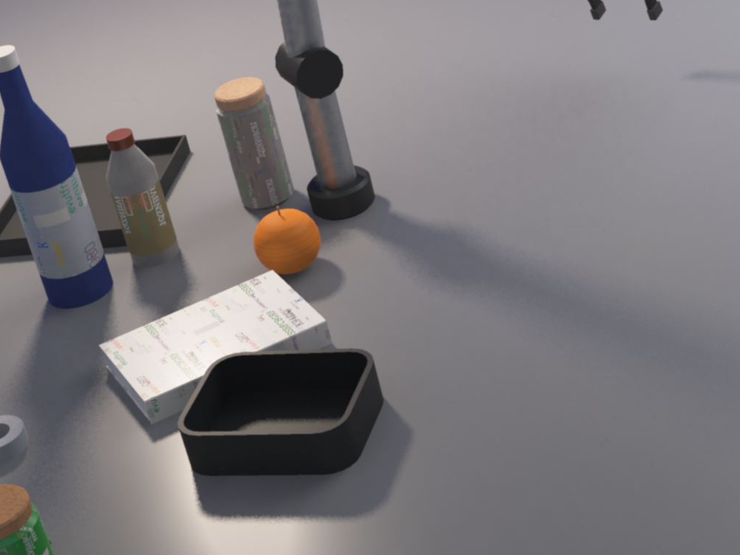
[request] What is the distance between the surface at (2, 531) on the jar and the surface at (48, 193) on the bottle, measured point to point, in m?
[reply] About 0.56 meters
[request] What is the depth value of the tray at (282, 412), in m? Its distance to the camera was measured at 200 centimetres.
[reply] 2 meters
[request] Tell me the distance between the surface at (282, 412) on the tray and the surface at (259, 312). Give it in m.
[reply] About 0.16 meters
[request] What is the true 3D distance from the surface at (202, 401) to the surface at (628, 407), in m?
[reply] About 0.41 meters
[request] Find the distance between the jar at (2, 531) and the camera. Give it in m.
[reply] About 1.75 meters
